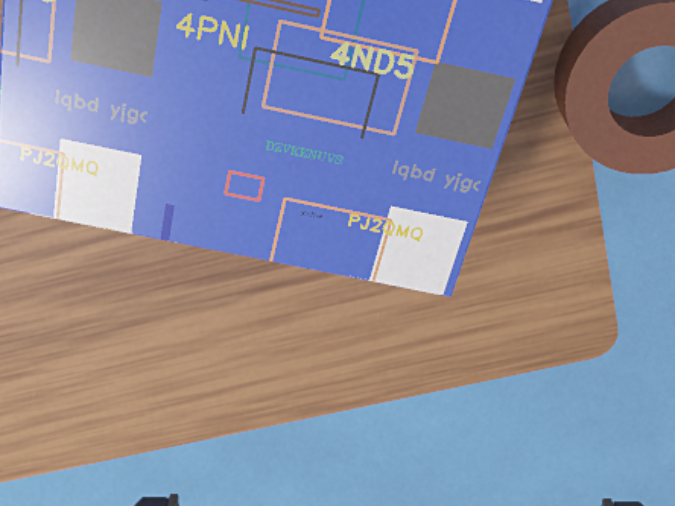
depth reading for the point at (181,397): 40.9 centimetres
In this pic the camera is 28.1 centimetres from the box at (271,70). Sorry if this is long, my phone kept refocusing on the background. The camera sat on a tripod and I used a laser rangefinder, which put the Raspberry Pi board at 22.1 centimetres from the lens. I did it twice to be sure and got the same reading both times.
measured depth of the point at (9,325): 39.5 centimetres
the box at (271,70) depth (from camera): 28.1 centimetres
